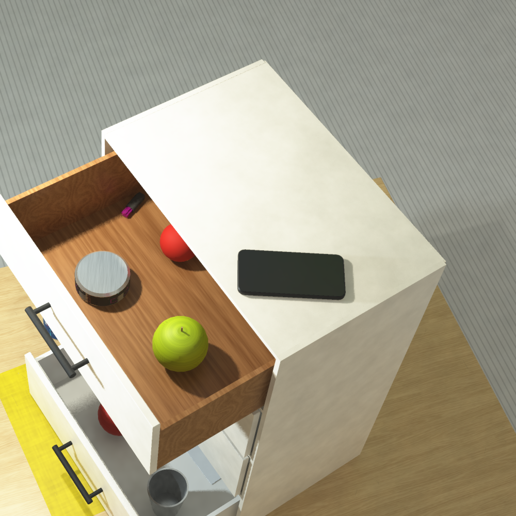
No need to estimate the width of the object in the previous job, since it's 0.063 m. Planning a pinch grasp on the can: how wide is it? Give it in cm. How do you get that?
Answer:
Distance from the camera ≈ 168.9 cm
Opposite edges: (75, 278), (129, 278)
Apparent size = 129 - 75 = 54 px
Focal length ≈ 1100 px
Real size = distance from the camera · apparent size / focal length = 168.9 · 54 / 1100 = 8.3 cm
